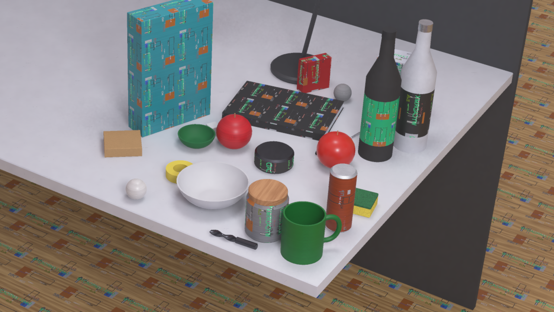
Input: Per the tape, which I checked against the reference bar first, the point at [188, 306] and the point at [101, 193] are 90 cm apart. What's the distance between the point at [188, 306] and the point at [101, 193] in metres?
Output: 0.9
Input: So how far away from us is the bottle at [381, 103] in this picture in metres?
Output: 2.28
